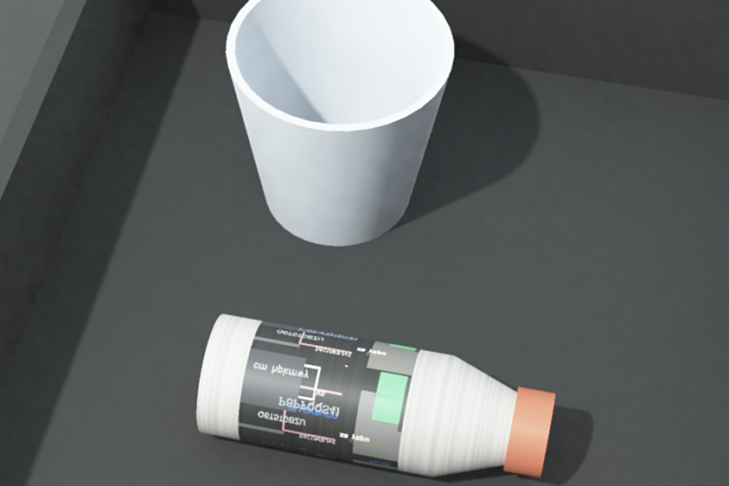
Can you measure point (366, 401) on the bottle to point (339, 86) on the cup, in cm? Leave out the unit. 16.2
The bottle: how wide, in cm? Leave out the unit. 4.3
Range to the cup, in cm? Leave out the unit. 70.3
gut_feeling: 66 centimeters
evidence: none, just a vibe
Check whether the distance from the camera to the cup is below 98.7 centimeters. yes
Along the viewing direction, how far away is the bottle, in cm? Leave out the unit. 59.8
